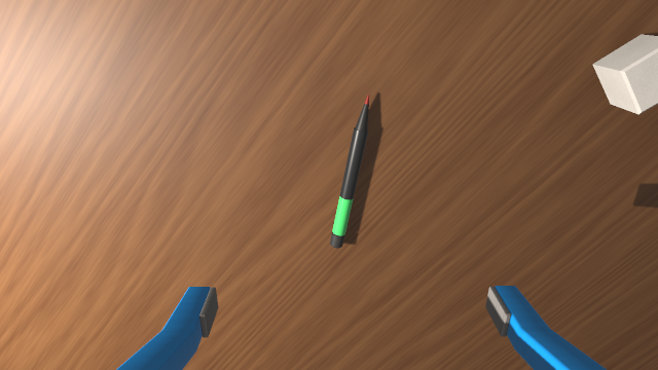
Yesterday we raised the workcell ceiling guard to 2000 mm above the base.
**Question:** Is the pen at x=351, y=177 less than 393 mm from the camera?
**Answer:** yep

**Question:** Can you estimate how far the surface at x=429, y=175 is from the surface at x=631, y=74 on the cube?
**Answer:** 116 mm

